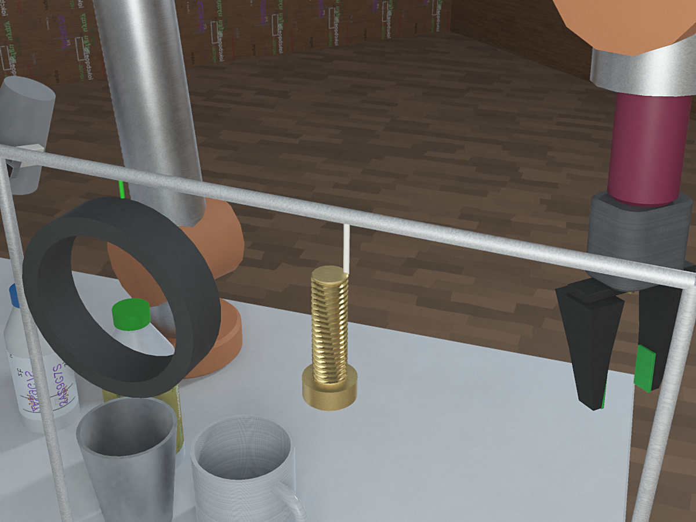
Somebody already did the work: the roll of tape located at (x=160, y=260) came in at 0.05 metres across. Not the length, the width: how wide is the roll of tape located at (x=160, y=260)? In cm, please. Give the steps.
Real size = 5.0 cm, as given
No estimate is needed, so the answer is 5.0 cm.
